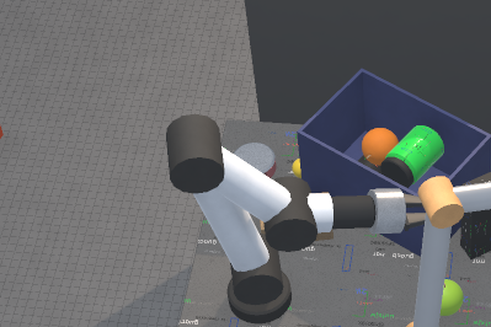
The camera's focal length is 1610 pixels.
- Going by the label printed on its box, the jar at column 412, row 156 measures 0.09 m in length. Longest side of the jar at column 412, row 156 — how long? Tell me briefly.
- 0.09 m end to end.
